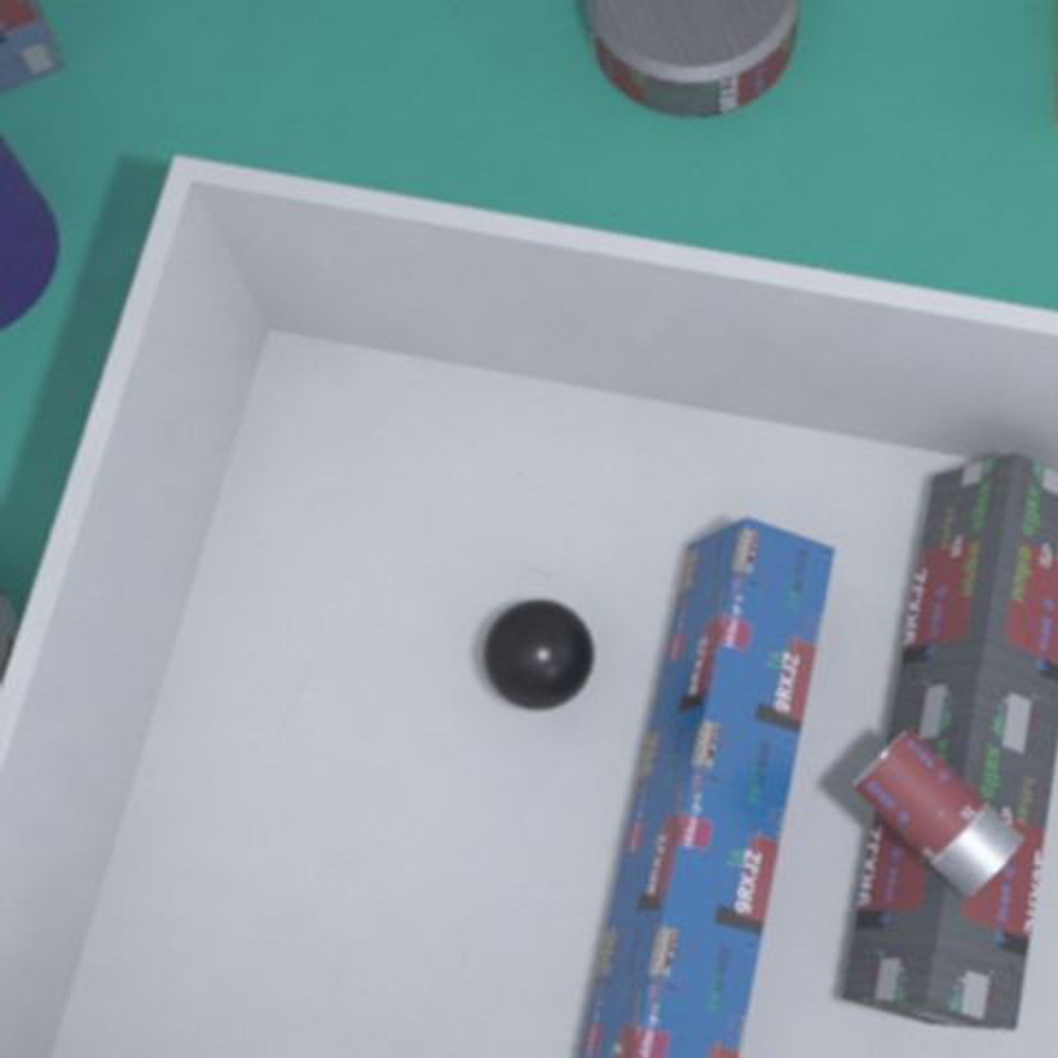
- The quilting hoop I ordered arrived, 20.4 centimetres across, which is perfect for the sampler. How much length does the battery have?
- I'd put the battery at 5.1 centimetres.
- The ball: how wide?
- The ball: about 3.8 centimetres.
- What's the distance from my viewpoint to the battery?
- That's 60.9 centimetres.
